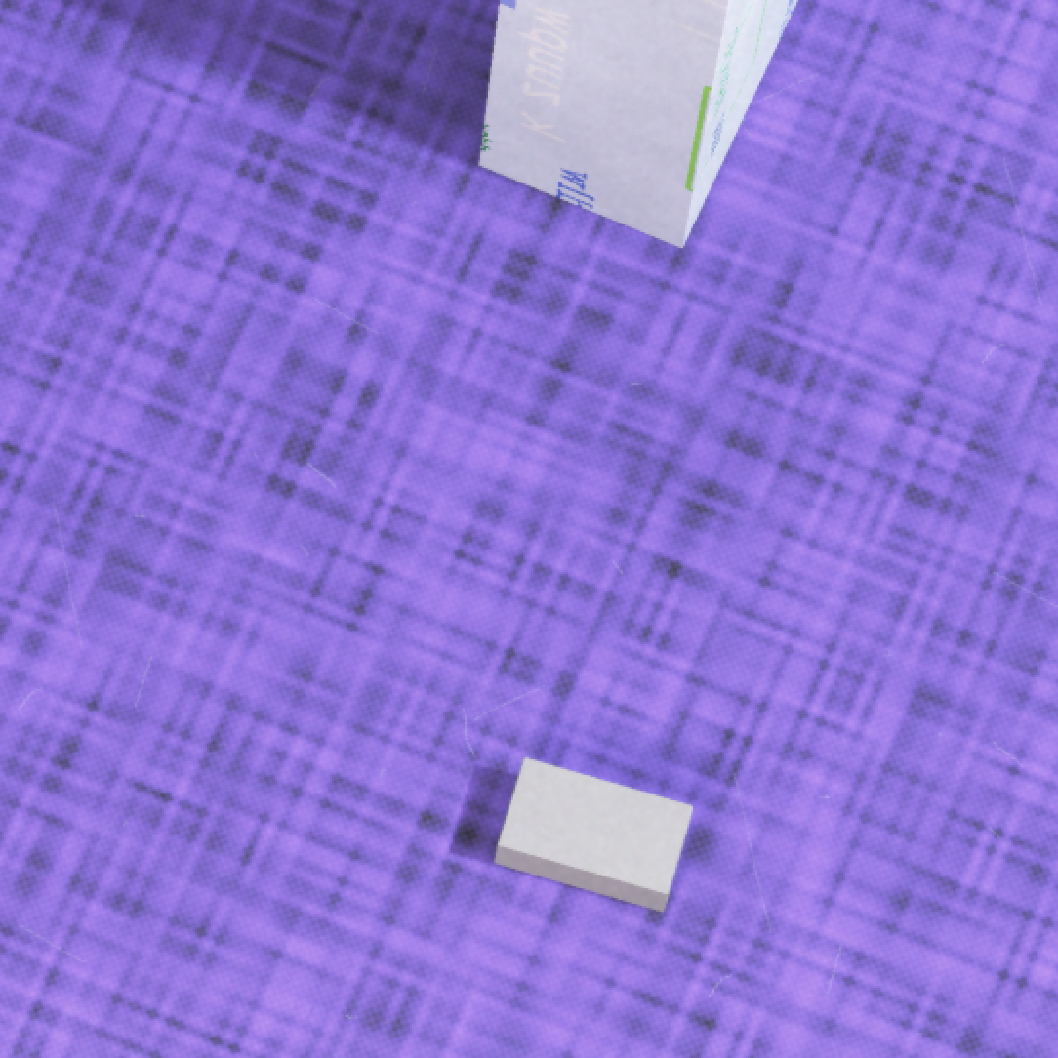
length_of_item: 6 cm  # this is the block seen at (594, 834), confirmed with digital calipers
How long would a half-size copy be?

3 cm

